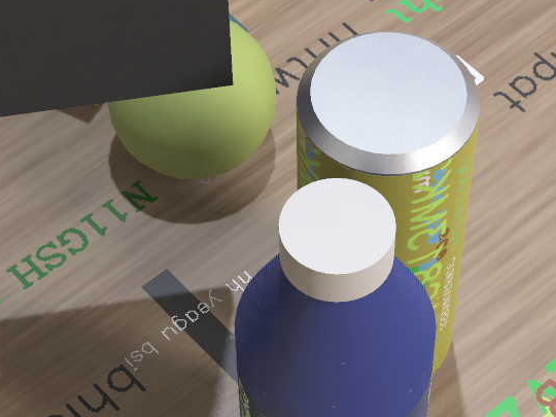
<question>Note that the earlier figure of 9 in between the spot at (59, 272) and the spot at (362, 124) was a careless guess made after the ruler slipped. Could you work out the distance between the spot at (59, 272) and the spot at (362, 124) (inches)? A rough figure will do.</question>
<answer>~7 in</answer>
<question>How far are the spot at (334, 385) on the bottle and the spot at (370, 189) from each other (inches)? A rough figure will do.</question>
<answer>~2 in</answer>
